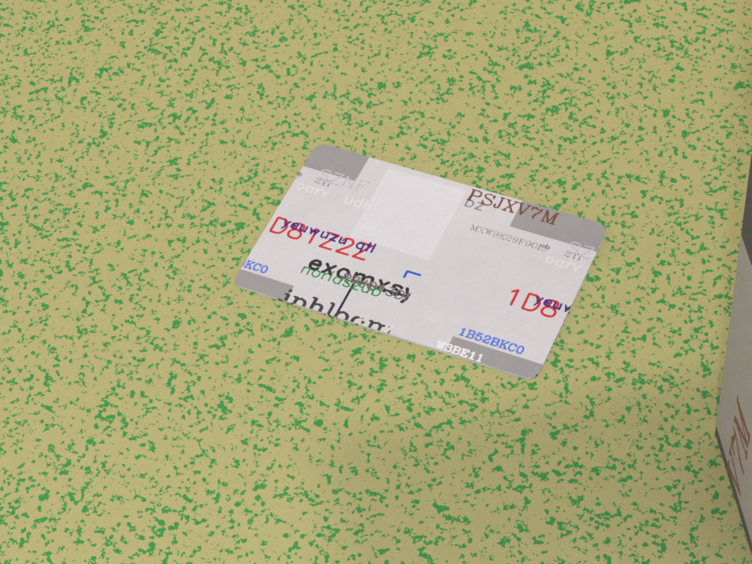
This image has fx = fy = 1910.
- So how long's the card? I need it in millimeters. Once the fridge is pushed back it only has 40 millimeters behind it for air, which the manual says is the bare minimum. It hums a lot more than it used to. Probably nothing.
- Approx. 86 millimeters.
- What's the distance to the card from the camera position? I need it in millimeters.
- Approx. 506 millimeters.
